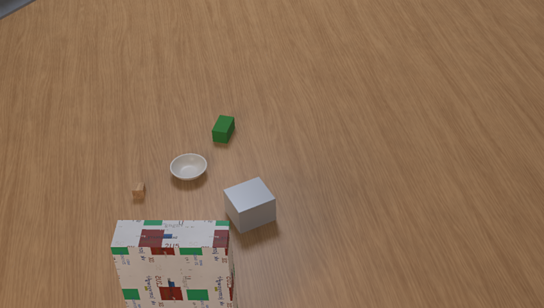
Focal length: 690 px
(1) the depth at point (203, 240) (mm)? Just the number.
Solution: 1053
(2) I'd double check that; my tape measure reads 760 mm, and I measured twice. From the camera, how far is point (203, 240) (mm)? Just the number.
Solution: 760
